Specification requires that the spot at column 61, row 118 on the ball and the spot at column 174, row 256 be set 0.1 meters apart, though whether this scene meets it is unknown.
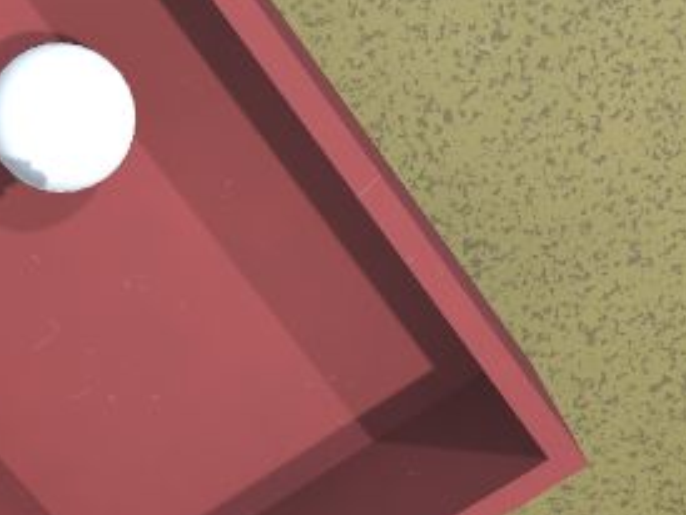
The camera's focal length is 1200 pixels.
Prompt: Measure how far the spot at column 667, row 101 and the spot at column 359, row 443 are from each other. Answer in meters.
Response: about 0.137 meters

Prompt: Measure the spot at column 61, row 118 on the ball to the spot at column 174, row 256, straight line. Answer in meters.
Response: about 0.069 meters

